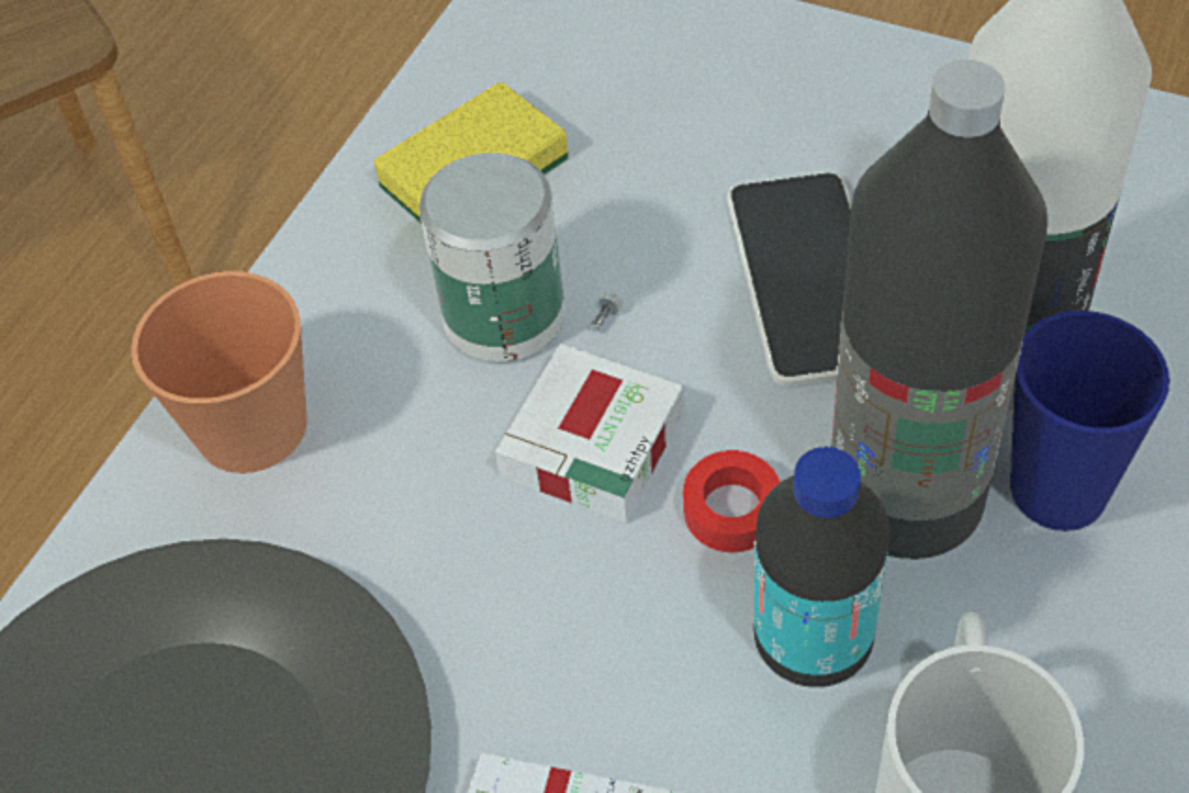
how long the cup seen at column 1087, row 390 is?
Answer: Approx. 12.4 cm.
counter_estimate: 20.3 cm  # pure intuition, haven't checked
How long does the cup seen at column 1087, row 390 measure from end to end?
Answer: Approx. 12.4 cm.
